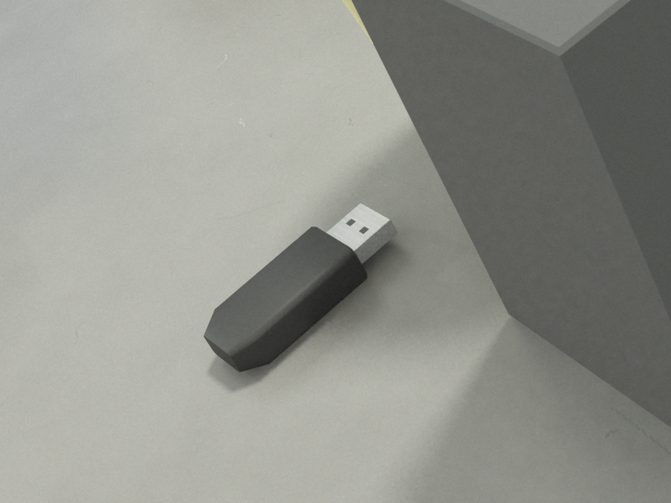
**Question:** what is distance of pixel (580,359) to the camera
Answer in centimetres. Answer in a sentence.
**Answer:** I'd estimate 34 cm.

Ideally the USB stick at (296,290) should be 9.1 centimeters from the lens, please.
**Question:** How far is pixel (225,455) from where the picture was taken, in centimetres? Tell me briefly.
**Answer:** About 36.7 cm.

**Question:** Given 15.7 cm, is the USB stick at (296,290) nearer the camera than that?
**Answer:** no

